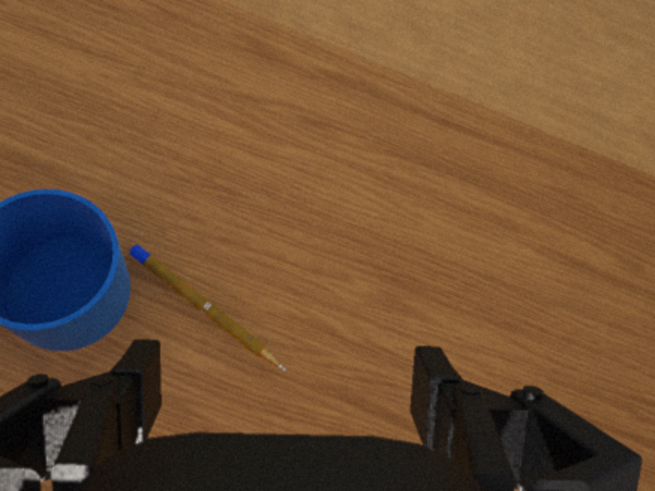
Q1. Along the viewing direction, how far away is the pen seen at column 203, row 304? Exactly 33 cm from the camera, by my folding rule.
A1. 33 cm

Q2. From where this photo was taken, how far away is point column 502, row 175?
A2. ~42.5 cm

